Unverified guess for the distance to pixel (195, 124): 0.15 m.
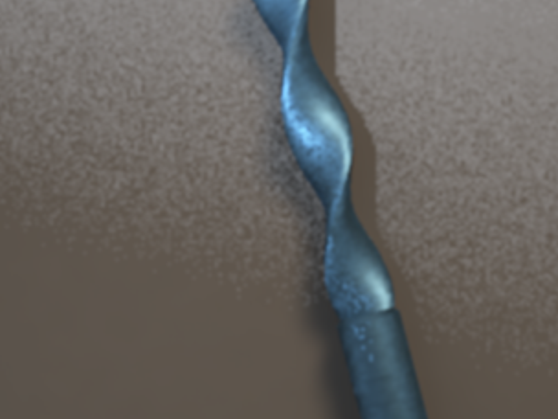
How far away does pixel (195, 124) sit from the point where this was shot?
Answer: roughly 0.125 m
